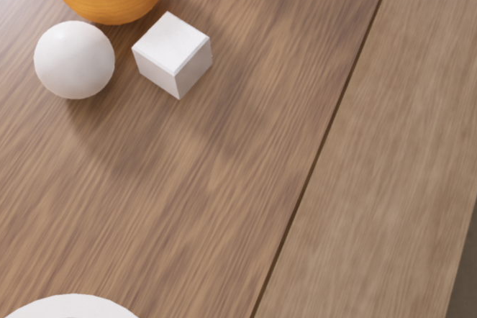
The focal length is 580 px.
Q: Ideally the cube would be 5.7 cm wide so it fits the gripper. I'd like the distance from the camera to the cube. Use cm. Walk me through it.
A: Actual size ~ 3.9 cm
Endpoints: (148, 31), (199, 77)
Apparent size = sqrt((199 - 148)**2 + (77 - 31)**2) = 69 px
Depth = focal length * actual size / apparent size = 580 * 3.9 / 69 = 32.8 cm
